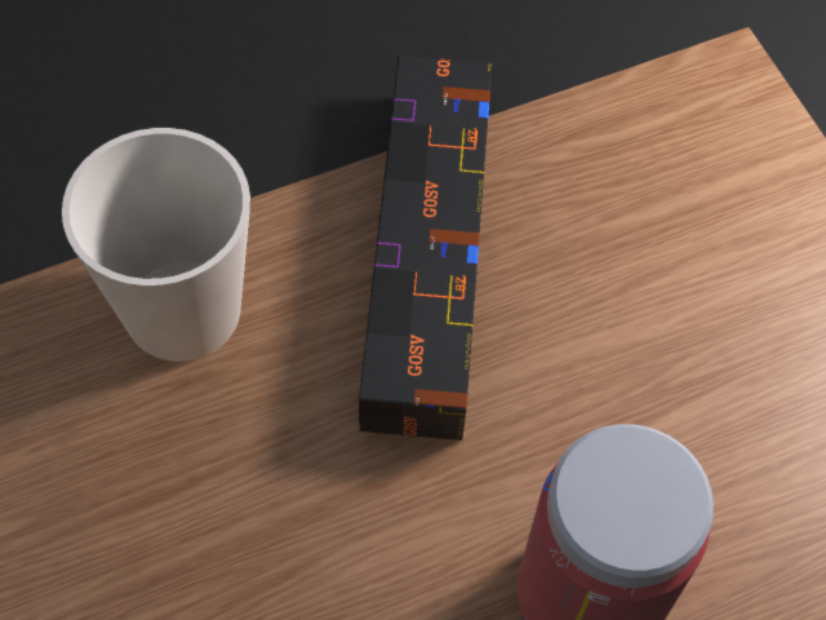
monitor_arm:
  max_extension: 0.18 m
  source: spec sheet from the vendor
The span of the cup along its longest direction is 0.1 m.
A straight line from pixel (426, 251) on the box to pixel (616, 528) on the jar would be 0.19 m long.
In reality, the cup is 0.07 m wide.
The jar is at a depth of 0.5 m.
